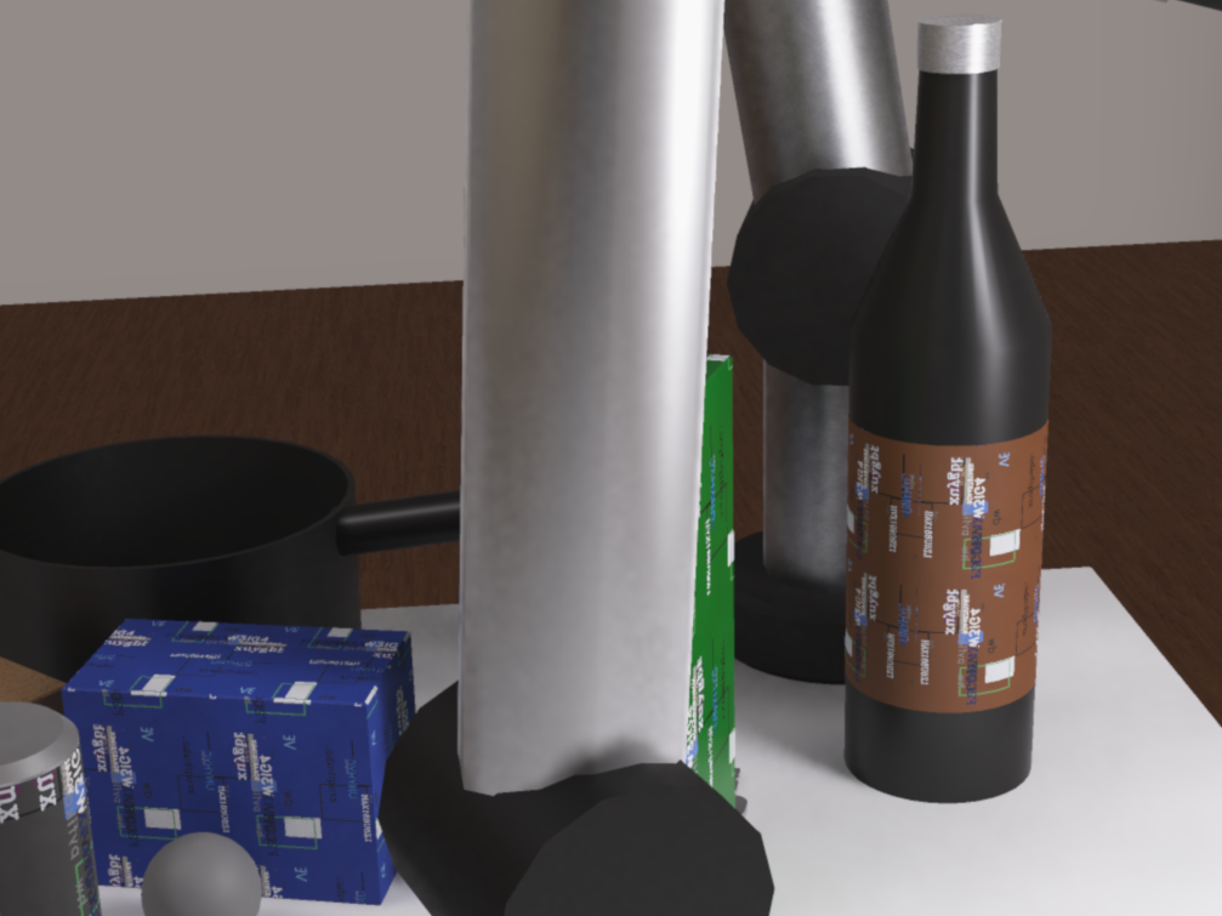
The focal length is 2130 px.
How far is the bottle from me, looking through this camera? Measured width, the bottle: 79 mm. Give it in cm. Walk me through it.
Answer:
Physical span = 7.9 cm (given)
Edge pixels: (848, 407), (1047, 410)
Span in the image = √((1047 - 848)² + (410 - 407)²) = 199 px
Depth = focal length × physical span / span in the image = 2130 × 7.9 / 199 = 84.6 cm
